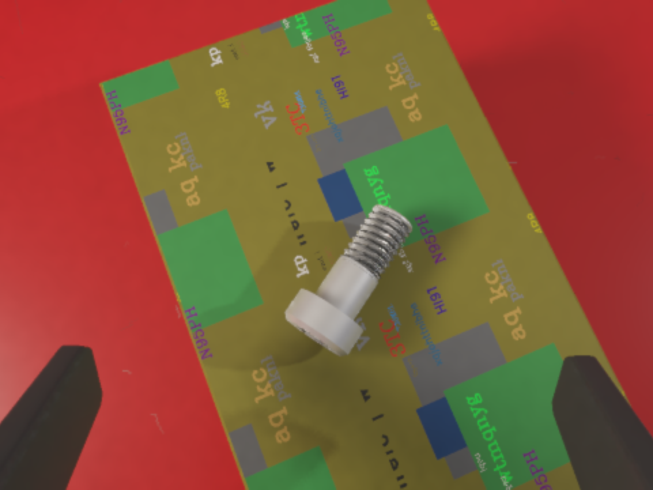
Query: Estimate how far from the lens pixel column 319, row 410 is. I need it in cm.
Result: 15.2
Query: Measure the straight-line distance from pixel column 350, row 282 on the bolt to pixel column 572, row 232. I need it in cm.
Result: 12.7
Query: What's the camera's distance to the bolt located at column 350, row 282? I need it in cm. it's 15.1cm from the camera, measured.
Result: 15.1
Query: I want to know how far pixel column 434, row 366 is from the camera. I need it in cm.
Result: 16.2
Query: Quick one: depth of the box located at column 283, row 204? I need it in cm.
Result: 17.2
